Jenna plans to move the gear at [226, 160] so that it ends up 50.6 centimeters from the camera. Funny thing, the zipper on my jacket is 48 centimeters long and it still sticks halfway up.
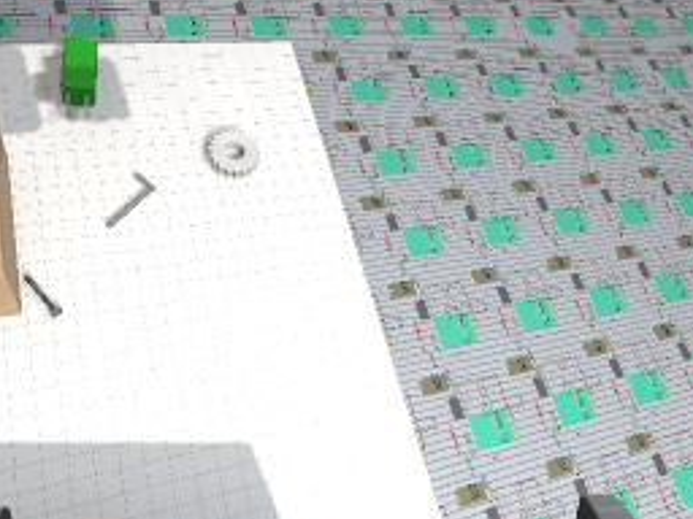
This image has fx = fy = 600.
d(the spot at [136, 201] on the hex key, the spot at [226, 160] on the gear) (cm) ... 7.2
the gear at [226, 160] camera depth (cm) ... 43.6
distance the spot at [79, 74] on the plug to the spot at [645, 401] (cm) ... 140.3
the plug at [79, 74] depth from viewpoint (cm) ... 40.6
